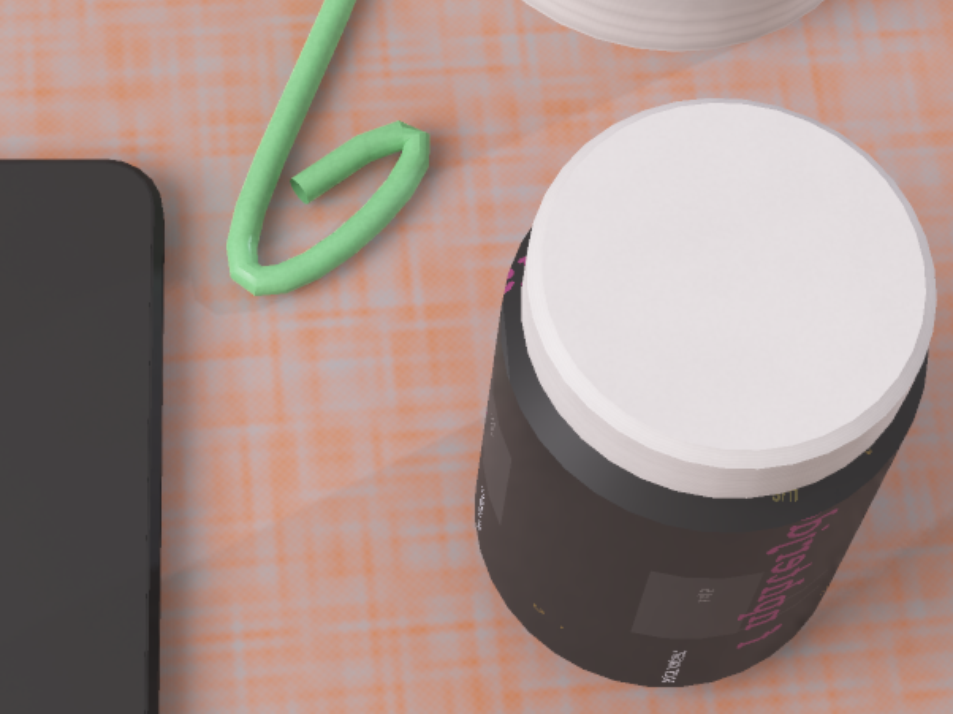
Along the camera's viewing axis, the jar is 364 millimetres out.
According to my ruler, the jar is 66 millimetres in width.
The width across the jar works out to 66 millimetres.
